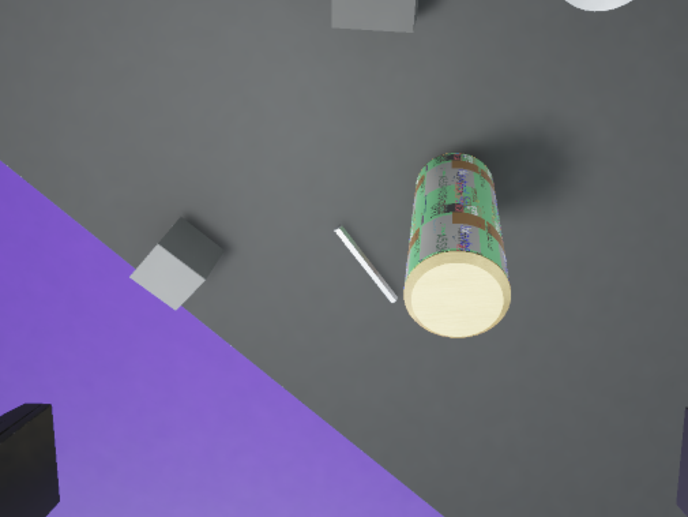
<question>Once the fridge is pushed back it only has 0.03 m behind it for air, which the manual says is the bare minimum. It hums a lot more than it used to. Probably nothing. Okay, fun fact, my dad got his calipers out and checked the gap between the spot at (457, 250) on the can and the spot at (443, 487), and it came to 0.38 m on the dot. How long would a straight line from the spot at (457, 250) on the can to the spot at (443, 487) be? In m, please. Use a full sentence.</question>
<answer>Between the spot at (457, 250) on the can and the spot at (443, 487), the distance is 0.38 m.</answer>
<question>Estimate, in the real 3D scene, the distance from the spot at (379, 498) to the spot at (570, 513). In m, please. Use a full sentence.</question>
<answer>In the real scene, the spot at (379, 498) and the spot at (570, 513) are separated by 1.599 m, point to point.</answer>
